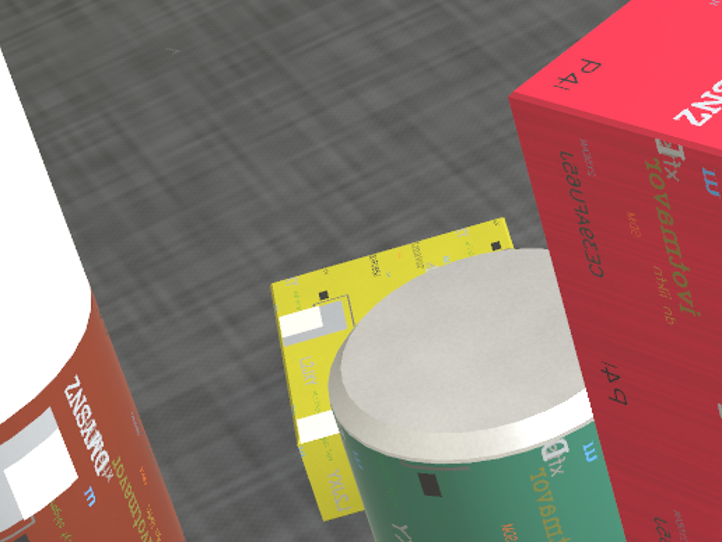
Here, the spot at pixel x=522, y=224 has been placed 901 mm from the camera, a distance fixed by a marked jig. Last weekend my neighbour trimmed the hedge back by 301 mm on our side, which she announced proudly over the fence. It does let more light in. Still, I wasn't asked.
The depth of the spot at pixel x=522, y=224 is 901 mm.
